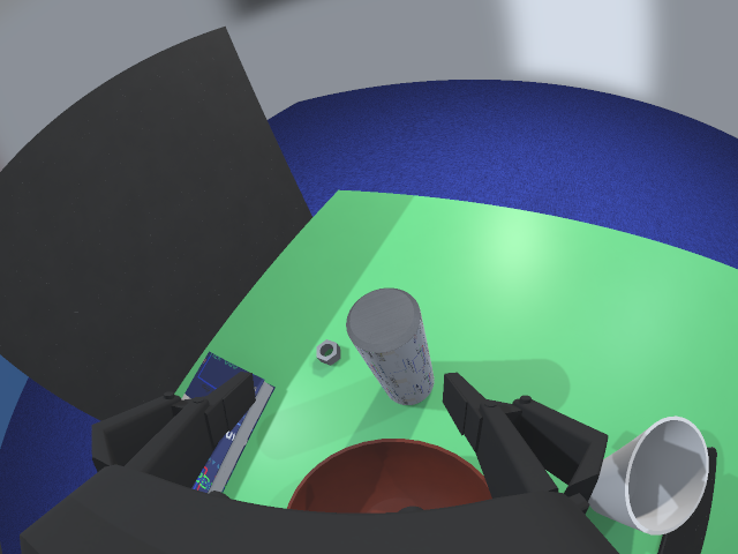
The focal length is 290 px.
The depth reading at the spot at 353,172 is 1.987m.
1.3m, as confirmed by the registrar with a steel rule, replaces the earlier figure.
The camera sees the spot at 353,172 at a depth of 1.3m.
